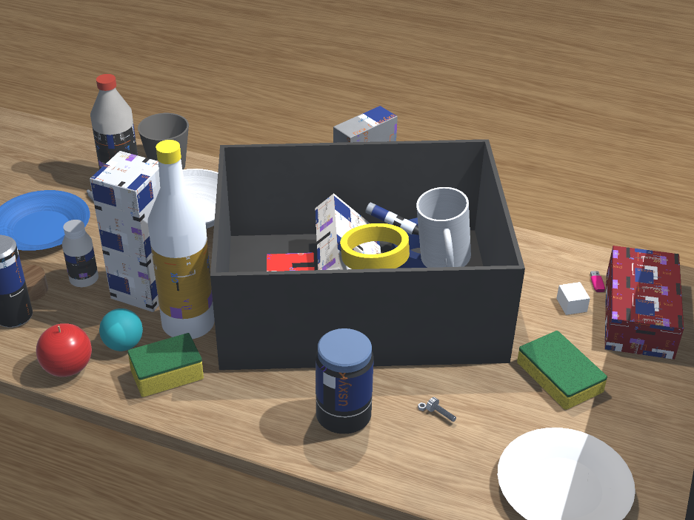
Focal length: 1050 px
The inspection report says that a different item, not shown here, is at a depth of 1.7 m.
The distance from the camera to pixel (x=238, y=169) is 1.58 m.
